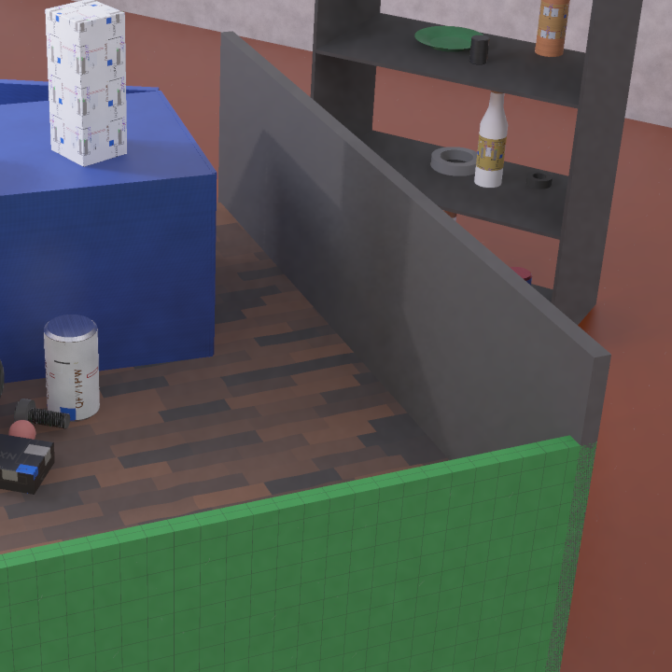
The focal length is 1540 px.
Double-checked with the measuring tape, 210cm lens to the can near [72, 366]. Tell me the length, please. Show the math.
Depth = 210.0 cm (as stated)
Edges: (70, 314), (73, 421)
Size in the image = sqrt((73 - 70)^2 + (421 - 314)^2) = 107 px
Real size = depth * size in the image / focal length = 210.0 * 107 / 1540 = 14.6 cm
